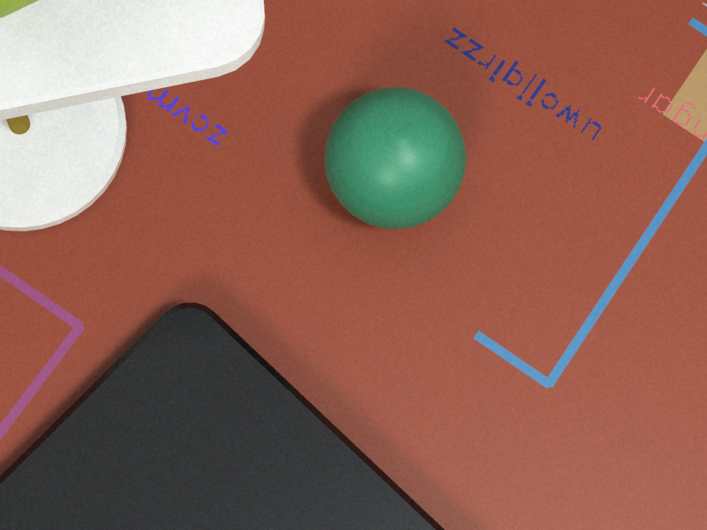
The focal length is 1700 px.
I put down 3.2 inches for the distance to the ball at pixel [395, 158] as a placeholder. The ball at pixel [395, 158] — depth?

approx. 18.1 inches

